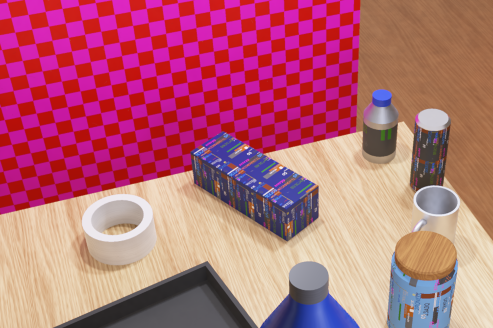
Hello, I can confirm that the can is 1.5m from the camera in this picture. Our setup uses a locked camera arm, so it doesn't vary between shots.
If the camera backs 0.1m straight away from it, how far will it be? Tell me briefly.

That comes to 1.6m.

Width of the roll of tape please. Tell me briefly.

The roll of tape has a width of 0.11m.

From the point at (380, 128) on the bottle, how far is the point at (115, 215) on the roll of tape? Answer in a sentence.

The 3D distance between the point at (380, 128) on the bottle and the point at (115, 215) on the roll of tape comes to 0.49m.

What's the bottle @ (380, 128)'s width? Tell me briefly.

The width of the bottle @ (380, 128) is 0.06m.

